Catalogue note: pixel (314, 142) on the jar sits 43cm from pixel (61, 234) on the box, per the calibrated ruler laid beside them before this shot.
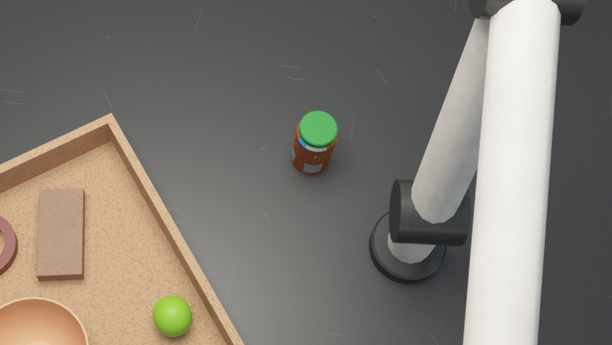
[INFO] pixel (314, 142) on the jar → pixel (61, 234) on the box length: 43cm
